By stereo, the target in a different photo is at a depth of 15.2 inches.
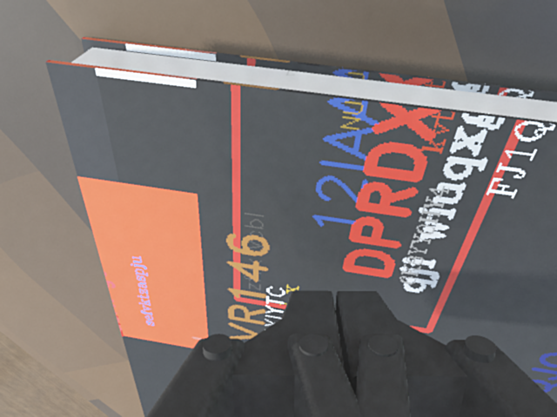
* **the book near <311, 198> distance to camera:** 3.5 inches
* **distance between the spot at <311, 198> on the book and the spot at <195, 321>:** 2.1 inches
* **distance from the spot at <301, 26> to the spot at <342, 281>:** 2.1 inches
